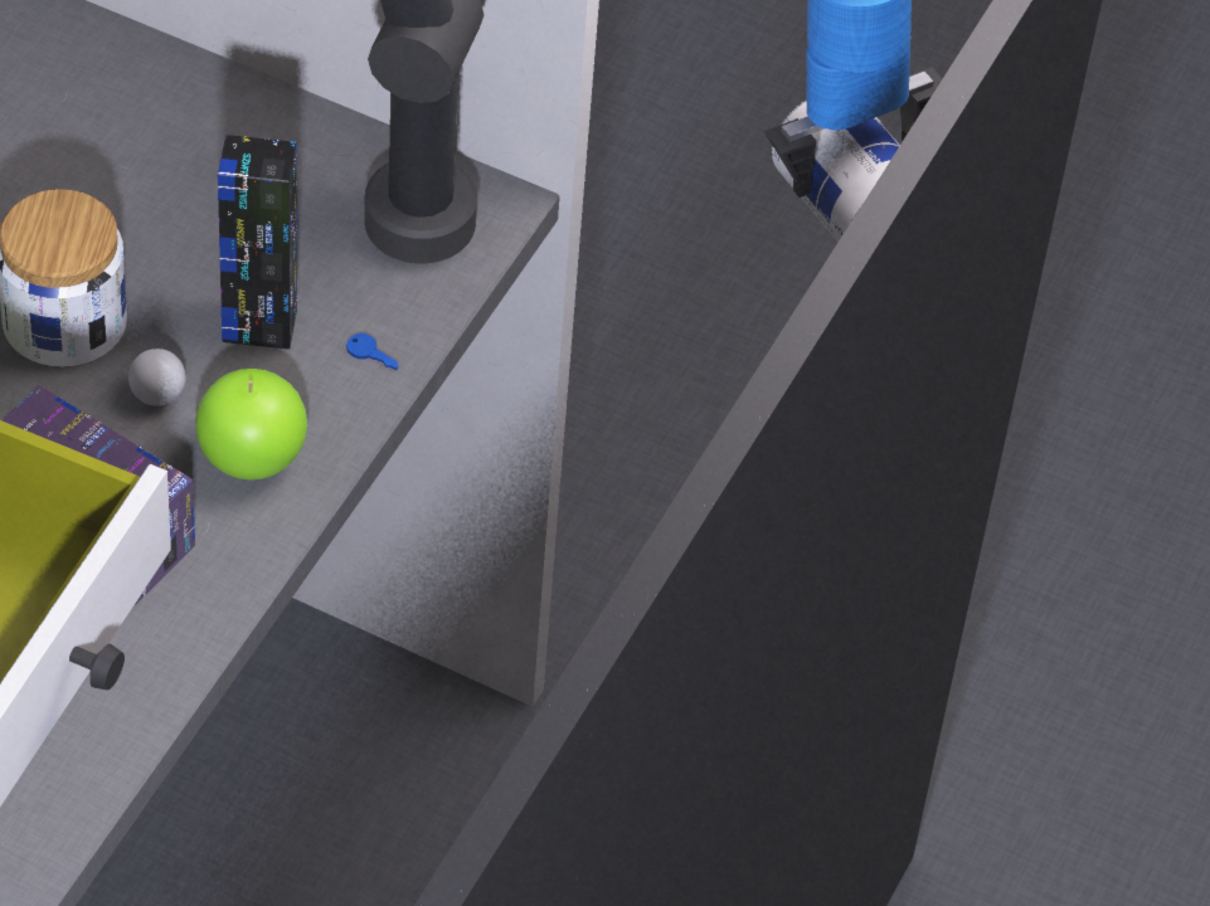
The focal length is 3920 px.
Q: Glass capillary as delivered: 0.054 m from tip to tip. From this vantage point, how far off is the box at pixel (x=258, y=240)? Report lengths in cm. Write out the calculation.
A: Actual span ≈ 5.3 cm
Edges: (219, 242), (296, 242)
Span in pixels = 296 − 219 = 77 px
Depth = focal length × actual span / span in pixels = 3920 × 5.3 / 77 = 269.8 cm
